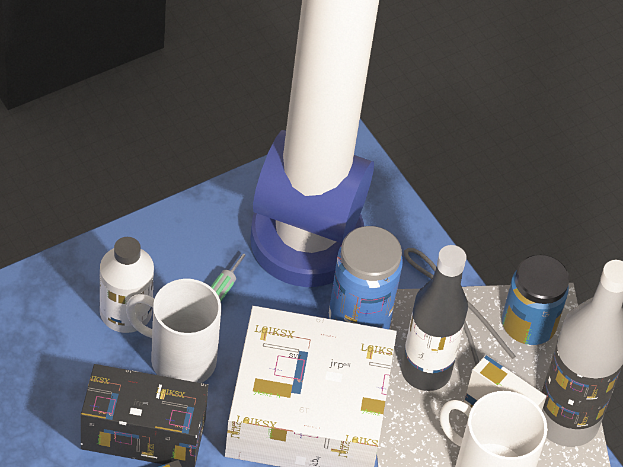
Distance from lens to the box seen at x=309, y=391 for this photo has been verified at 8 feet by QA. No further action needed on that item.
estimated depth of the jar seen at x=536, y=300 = 8.3 feet
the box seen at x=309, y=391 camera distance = 8 feet
